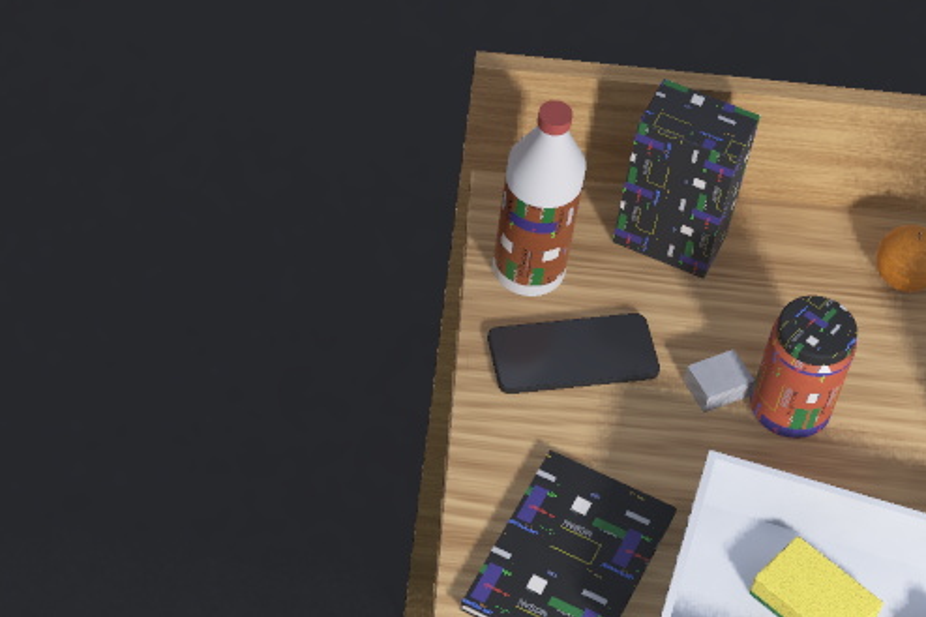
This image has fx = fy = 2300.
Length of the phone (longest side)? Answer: 0.15 m end to end.
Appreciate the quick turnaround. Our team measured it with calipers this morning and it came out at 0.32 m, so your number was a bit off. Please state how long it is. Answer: It's 0.32 m.
